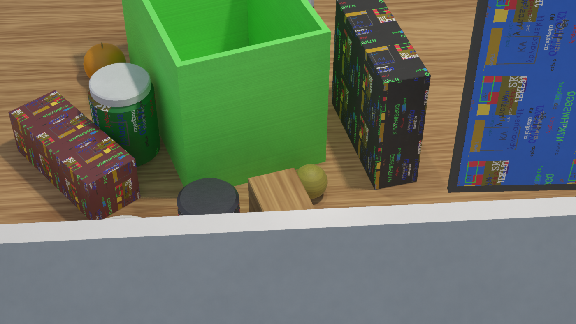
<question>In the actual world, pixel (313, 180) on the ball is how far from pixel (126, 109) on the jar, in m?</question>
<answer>0.26</answer>
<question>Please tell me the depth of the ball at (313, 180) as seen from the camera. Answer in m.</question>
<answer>1.25</answer>
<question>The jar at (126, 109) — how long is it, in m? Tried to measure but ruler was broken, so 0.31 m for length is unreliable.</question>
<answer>0.12</answer>
